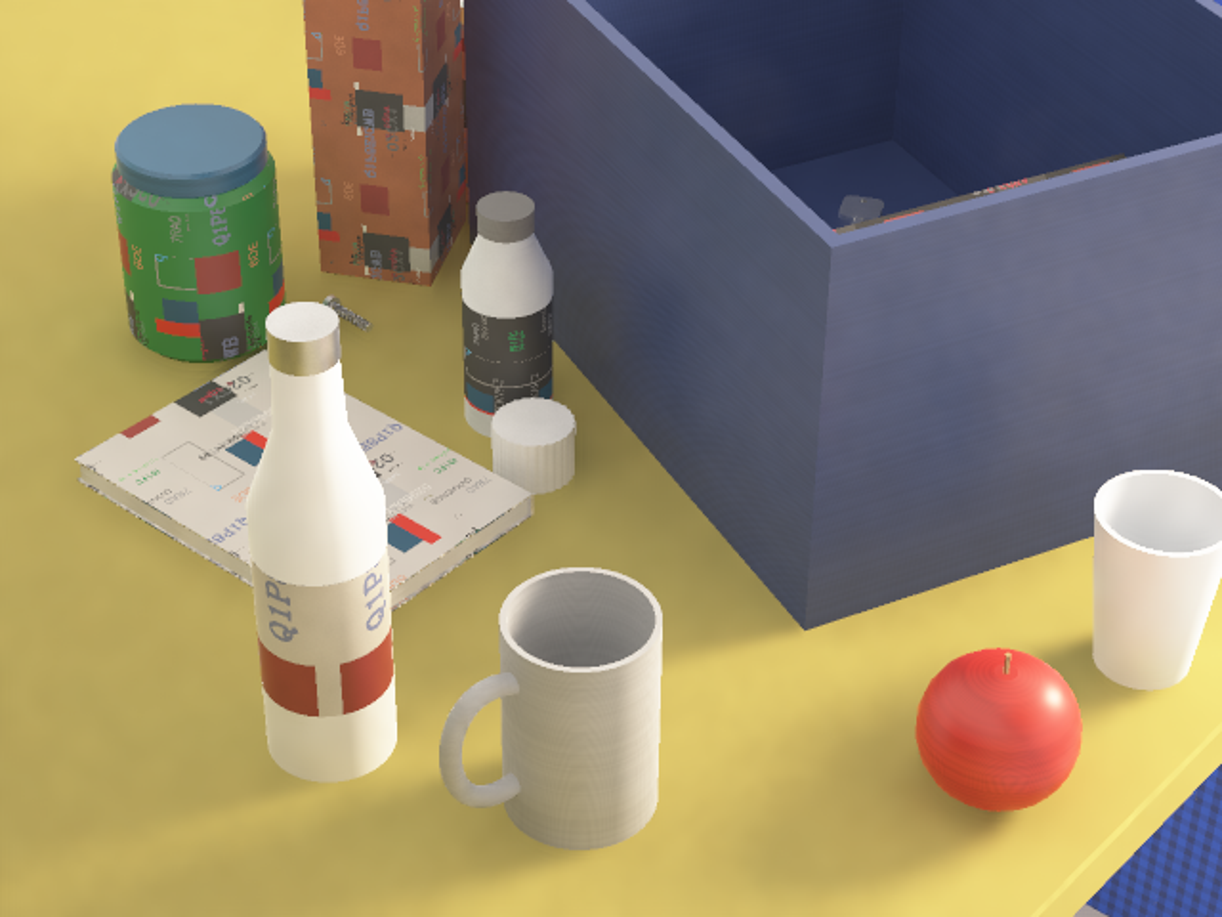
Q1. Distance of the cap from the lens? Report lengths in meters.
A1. around 1.34m

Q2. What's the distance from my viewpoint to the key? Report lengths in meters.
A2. around 1.58m

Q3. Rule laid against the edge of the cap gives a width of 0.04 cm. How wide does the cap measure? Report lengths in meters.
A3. 0.04 cm can't be right. It looks like about 0.04m.

